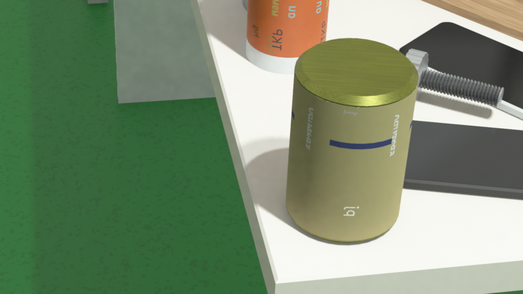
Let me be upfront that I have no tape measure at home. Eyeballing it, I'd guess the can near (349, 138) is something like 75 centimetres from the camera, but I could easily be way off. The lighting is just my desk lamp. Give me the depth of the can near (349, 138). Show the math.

Actual size ~ 7.2 cm
Edges: (290, 132), (408, 147)
Size in the image = sqrt((408 - 290)**2 + (147 - 132)**2) = 119 px
Focal length ~ 1100 px
Distance = focal length * actual size / size in the image = 1100 * 7.2 / 119 = 66.6 cm
